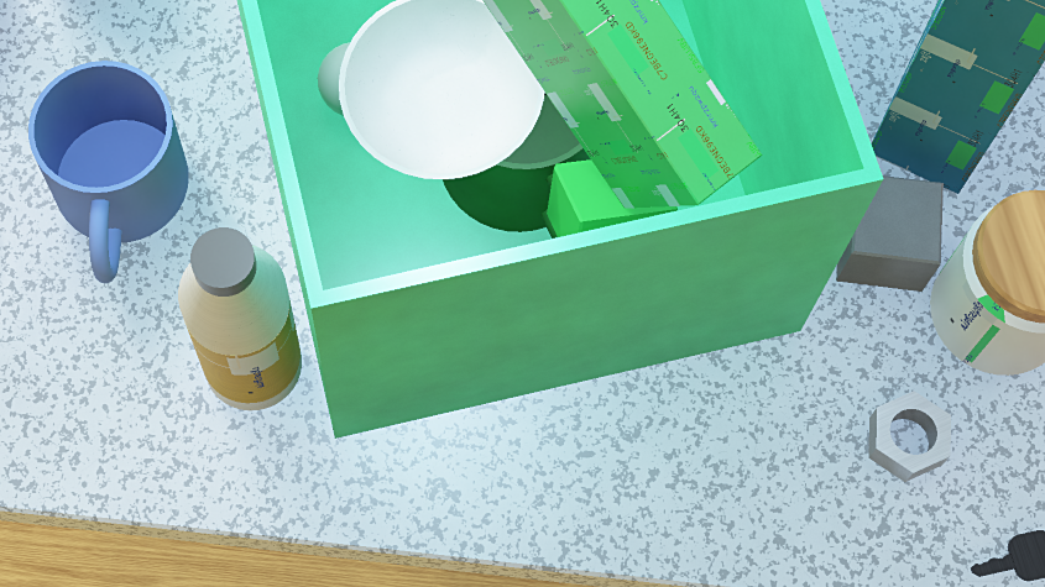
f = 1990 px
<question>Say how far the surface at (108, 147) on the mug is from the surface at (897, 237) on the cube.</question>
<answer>43.8 centimeters</answer>
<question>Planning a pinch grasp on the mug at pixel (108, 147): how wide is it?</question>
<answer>7.3 centimeters</answer>
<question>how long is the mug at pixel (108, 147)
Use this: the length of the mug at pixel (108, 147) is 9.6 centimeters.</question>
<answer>9.6 centimeters</answer>
